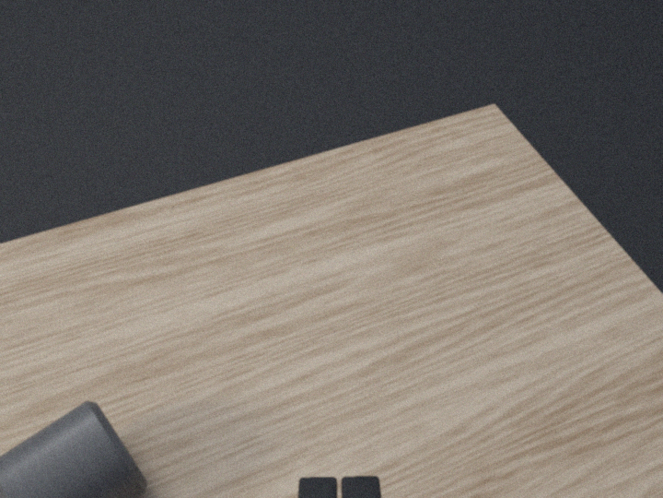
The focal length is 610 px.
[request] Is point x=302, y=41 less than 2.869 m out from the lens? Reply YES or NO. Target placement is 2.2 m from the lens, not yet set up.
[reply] YES
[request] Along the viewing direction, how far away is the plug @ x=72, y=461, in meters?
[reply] 0.227 m
